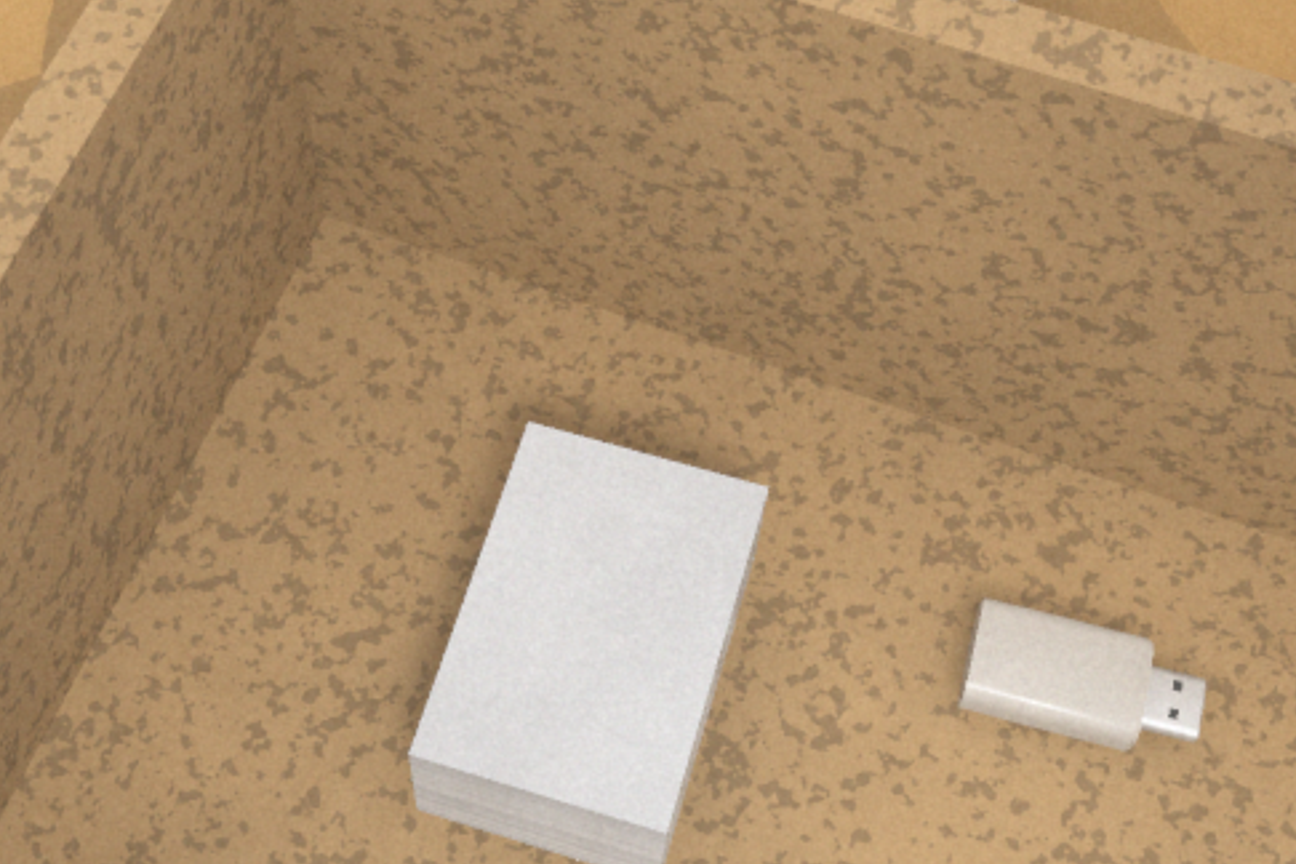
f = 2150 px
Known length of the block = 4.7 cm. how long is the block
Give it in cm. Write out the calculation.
Physical size = 4.7 cm, as given
There's nothing to calculate: the length is 4.7 cm.
